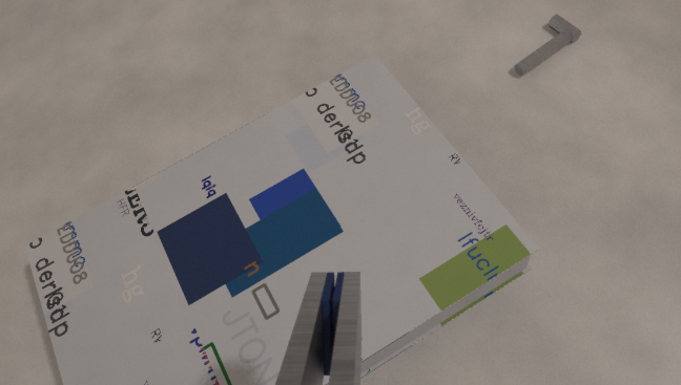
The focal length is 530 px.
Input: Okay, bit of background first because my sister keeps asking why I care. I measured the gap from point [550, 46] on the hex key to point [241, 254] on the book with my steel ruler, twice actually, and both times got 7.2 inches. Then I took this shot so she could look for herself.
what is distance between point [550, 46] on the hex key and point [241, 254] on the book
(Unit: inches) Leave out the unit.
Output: 7.2
